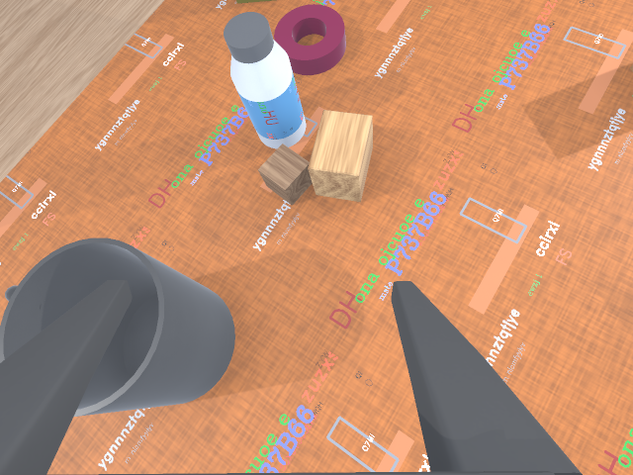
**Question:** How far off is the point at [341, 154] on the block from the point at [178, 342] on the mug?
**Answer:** 16 cm

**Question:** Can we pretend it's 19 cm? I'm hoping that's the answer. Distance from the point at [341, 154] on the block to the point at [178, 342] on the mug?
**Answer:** approx 16 cm

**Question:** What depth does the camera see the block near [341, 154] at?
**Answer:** I'd estimate 29 cm.

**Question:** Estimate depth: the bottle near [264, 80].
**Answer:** It's roughly 28 cm from the lens.

